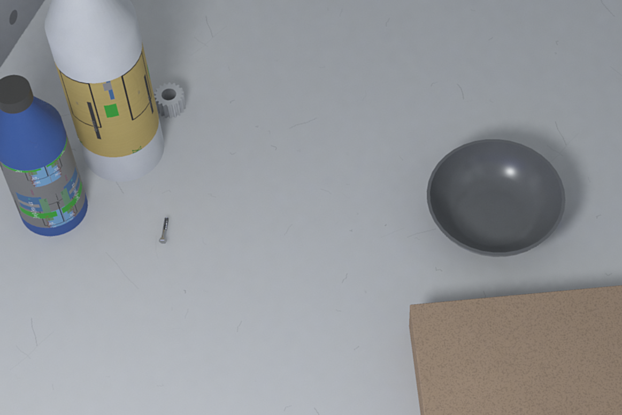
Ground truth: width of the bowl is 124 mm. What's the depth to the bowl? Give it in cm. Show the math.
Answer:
Actual size = 12.4 cm (your figure)
Endpoints: (427, 198), (565, 198)
Size in the image = 565 - 427 = 138 px
Focal length ~ 1410 px
Distance = focal length * actual size / size in the image = 1410 * 12.4 / 138 = 126.7 cm
